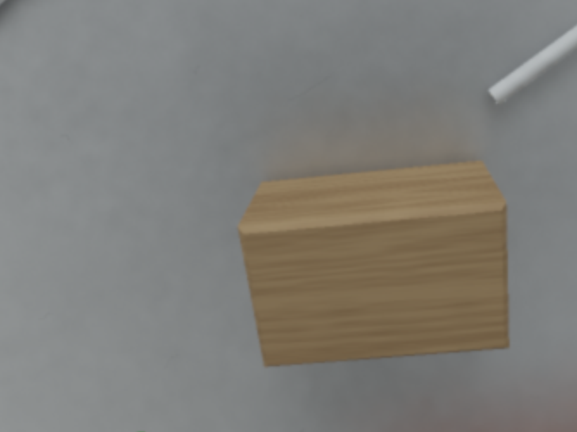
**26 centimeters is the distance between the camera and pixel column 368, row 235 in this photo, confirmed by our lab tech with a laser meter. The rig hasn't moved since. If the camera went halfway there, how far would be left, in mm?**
130

